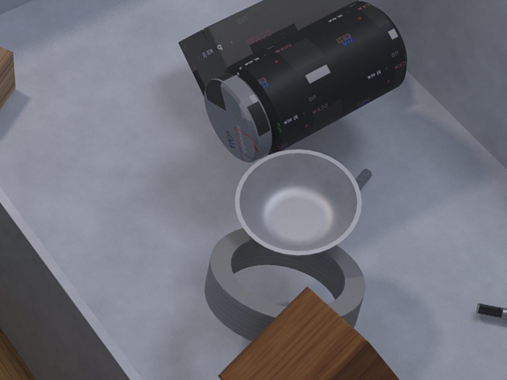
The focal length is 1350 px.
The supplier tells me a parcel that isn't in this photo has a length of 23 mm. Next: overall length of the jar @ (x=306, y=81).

148 mm

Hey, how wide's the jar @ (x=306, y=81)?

69 mm

